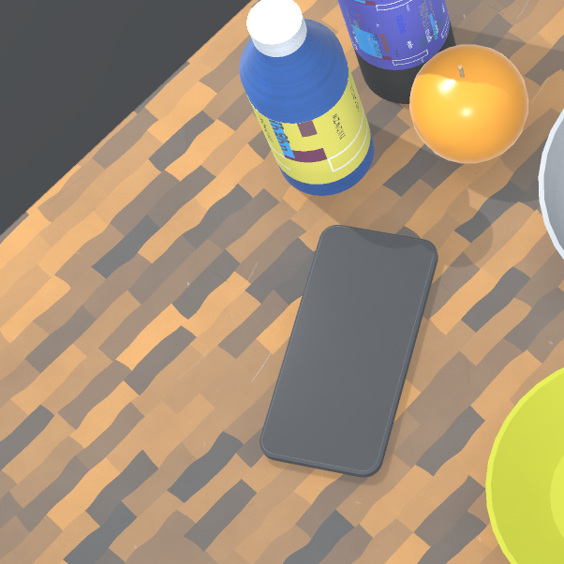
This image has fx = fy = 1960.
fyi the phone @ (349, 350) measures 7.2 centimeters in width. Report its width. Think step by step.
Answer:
True size = 7.2 cm (as stated)
So the width is 7.2 cm.
